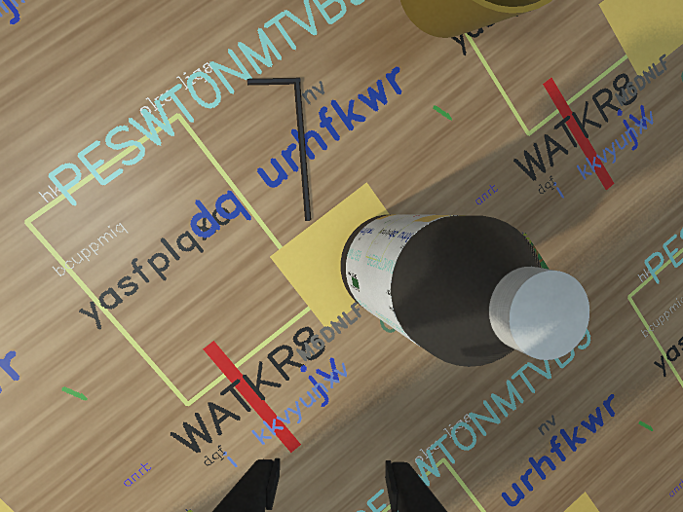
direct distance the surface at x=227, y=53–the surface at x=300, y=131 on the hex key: 0.062 m.
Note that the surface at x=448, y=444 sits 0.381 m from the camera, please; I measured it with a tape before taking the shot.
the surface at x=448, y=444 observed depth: 0.381 m.
